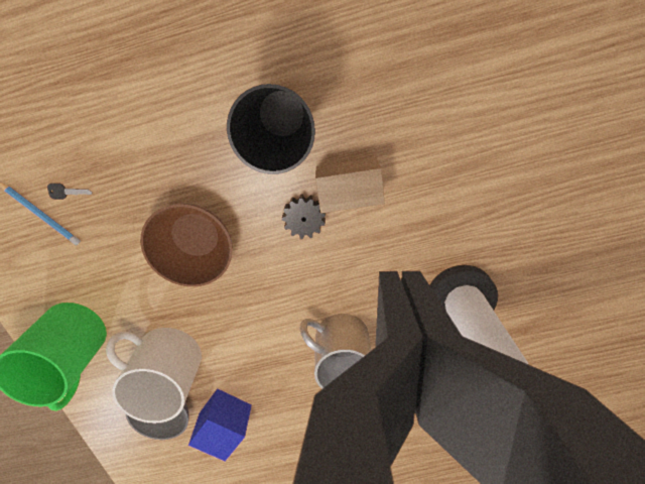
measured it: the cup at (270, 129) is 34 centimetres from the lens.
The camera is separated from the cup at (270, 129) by 34 centimetres.
